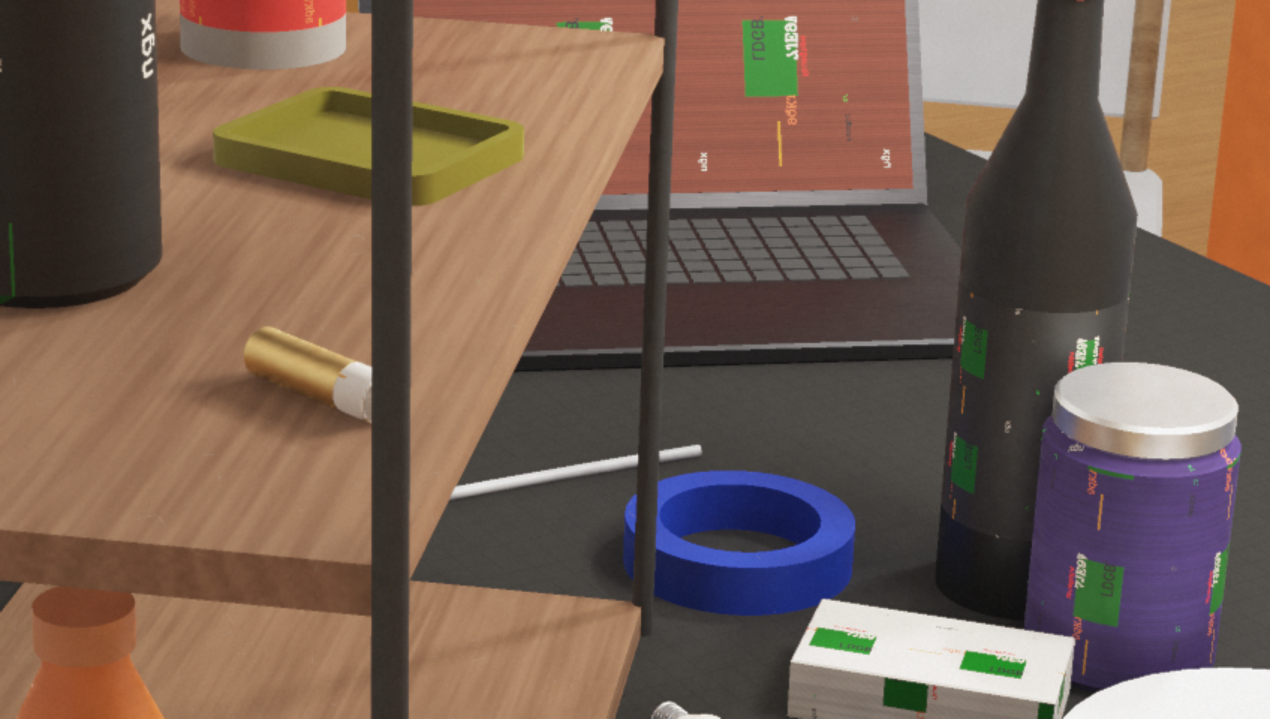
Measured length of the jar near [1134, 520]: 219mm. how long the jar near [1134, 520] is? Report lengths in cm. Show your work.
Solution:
Real size: about 21.9 cm, as given
So the length is 21.9 cm.
